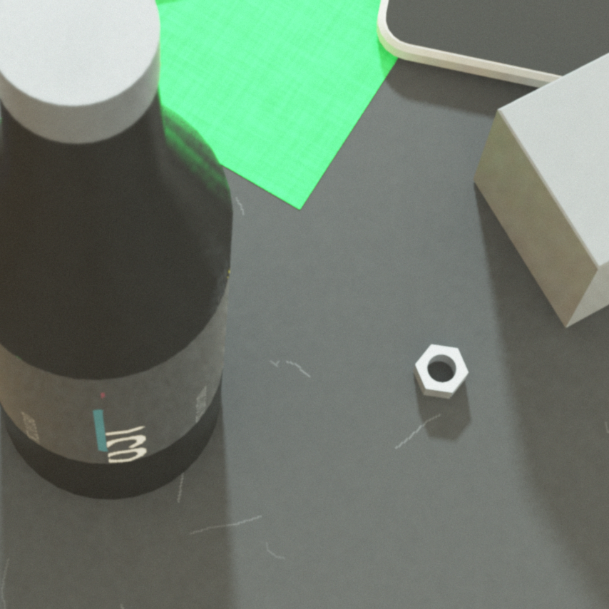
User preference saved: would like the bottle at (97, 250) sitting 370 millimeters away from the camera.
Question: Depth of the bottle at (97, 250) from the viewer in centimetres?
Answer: 42.8cm

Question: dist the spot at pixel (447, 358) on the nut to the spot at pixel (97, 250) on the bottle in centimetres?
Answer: 18.9cm

